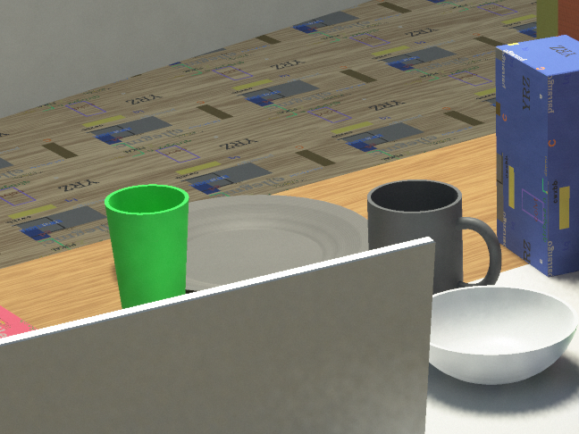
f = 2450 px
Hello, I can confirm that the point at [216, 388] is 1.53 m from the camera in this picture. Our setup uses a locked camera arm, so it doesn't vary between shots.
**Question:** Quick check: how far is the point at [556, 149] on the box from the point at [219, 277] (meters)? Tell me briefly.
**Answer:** Straight line: 0.3 m.

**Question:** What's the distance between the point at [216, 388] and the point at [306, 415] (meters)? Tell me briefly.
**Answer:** It comes to 0.08 m.

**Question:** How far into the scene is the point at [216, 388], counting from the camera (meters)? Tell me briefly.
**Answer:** 1.53 m, going by the figure you gave.

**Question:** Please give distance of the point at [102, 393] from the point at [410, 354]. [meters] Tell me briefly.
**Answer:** I get 0.22 m.

